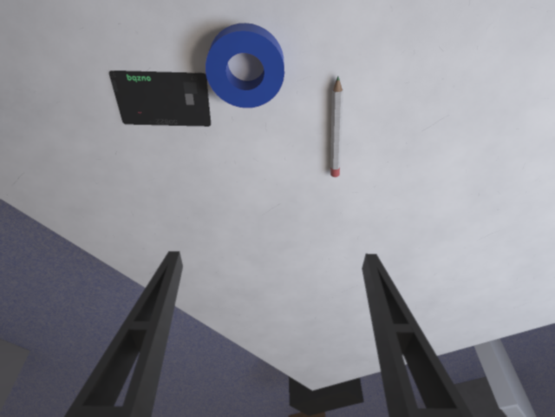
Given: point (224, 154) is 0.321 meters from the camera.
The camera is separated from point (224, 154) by 0.321 meters.
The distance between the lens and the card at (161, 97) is 0.285 meters.
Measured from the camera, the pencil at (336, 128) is 0.296 meters away.
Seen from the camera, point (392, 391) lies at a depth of 0.078 meters.
